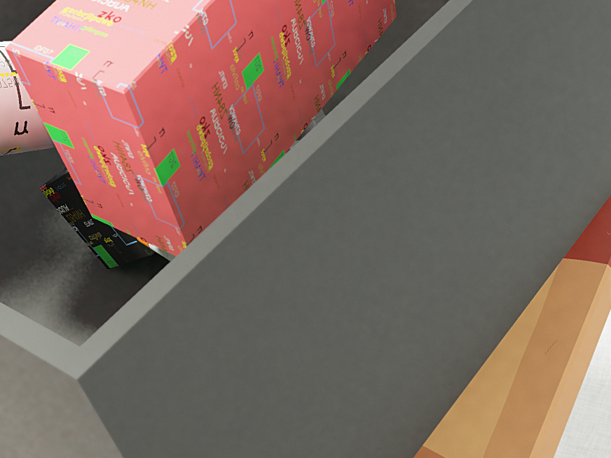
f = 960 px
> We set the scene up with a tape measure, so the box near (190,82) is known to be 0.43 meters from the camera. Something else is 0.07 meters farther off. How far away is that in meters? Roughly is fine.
0.5 meters.
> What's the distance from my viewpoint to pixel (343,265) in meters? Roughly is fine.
Approximately 0.4 meters.
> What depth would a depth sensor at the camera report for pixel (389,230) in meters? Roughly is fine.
Approximately 0.42 meters.
